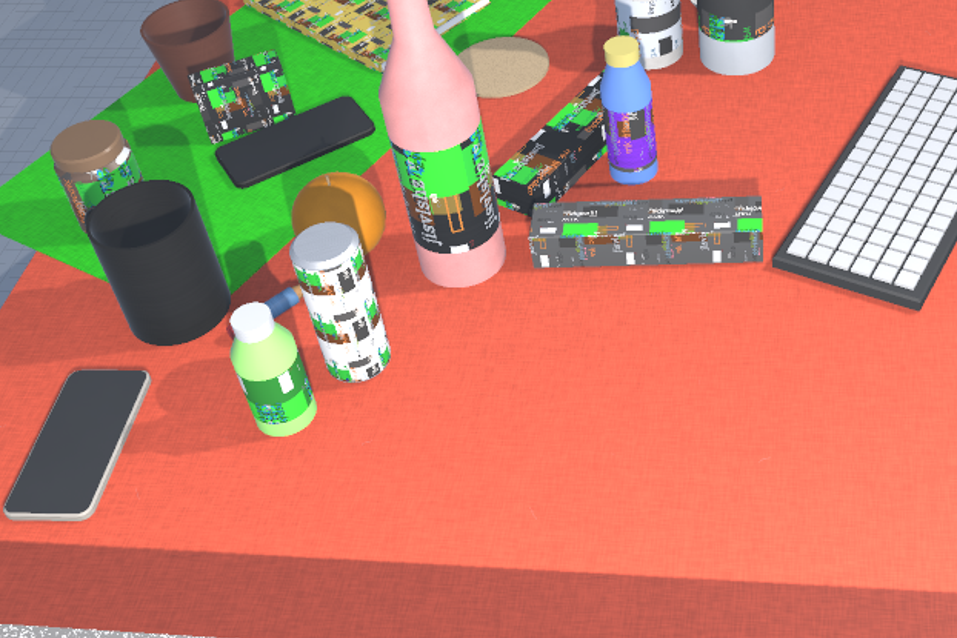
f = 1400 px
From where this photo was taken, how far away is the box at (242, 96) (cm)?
around 136.6 centimetres
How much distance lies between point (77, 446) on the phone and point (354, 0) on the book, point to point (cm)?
around 62.8 centimetres
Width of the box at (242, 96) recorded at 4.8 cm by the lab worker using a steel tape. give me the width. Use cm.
4.8 centimetres
